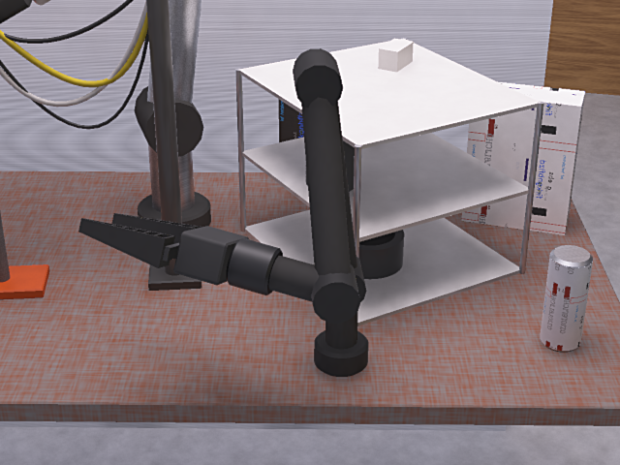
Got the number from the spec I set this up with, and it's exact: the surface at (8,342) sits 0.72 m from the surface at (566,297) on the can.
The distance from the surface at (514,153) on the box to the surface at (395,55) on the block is 0.25 m.
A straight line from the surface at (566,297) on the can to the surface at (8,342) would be 0.72 m long.
